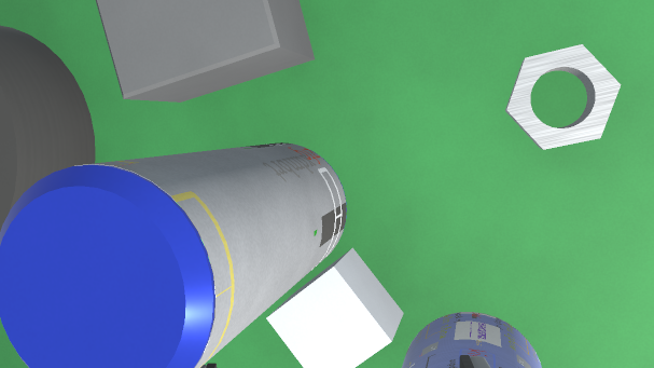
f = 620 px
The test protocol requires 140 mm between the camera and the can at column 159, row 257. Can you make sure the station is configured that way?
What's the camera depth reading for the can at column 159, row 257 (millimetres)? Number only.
121
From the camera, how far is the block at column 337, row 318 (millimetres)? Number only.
220
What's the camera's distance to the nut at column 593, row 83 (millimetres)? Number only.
207
